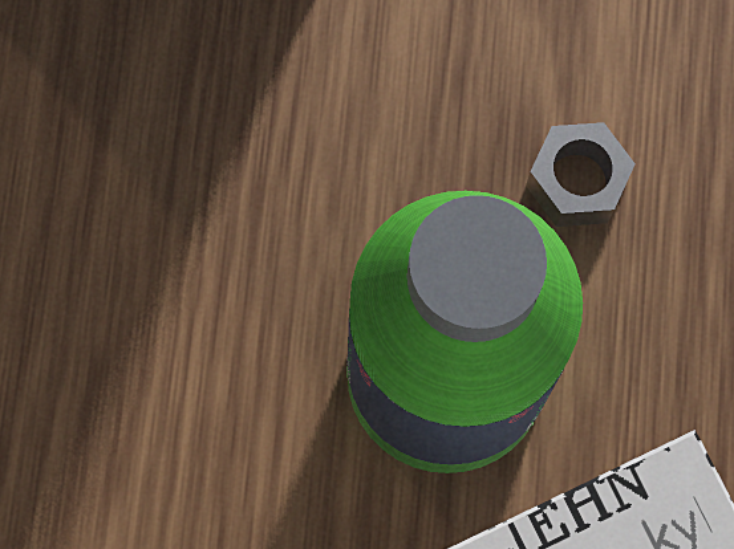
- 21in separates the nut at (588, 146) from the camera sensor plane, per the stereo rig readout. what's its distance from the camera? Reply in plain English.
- The camera is 21in from the nut at (588, 146).
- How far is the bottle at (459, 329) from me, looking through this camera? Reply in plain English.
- 16.2in from the camera.
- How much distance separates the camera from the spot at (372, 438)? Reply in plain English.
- That's 20.4in.
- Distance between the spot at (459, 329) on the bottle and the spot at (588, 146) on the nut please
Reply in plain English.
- It comes to 5.4in.
